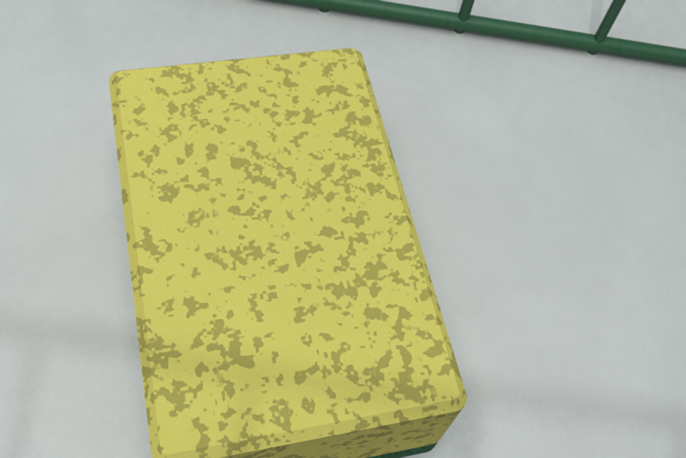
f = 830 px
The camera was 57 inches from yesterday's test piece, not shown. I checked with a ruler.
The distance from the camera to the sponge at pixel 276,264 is 7 inches.
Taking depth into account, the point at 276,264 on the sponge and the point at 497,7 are 6 inches apart.
